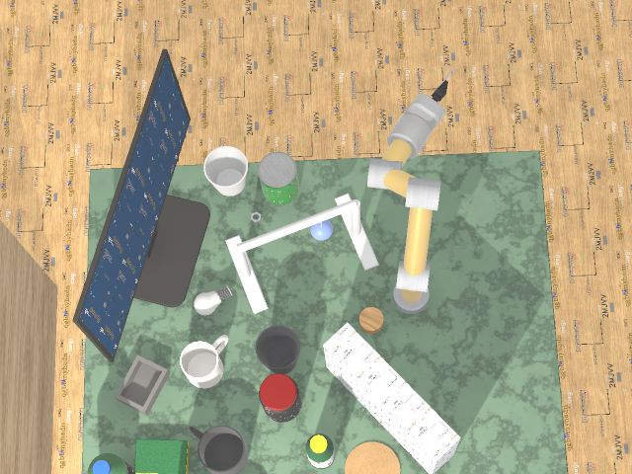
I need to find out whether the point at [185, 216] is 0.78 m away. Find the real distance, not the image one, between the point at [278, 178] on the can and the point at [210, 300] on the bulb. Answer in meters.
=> 0.27
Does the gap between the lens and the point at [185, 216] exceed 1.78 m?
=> Yes
